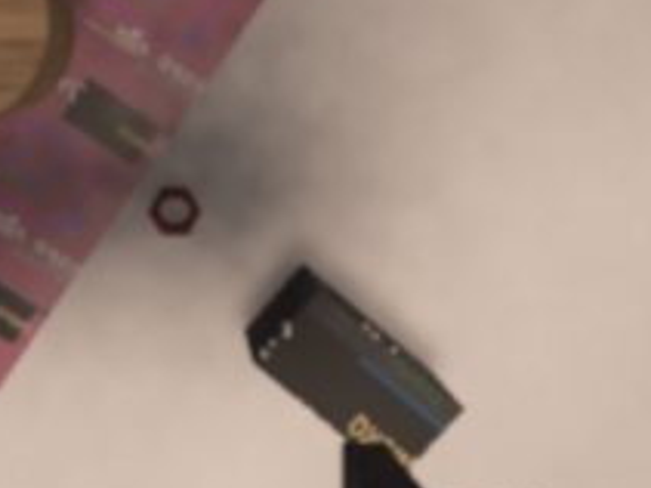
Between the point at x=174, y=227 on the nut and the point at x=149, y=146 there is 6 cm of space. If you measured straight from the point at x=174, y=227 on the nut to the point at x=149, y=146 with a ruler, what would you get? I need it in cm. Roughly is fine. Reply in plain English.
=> Straight-line distance, the point at x=174, y=227 on the nut to the point at x=149, y=146: 6 cm.
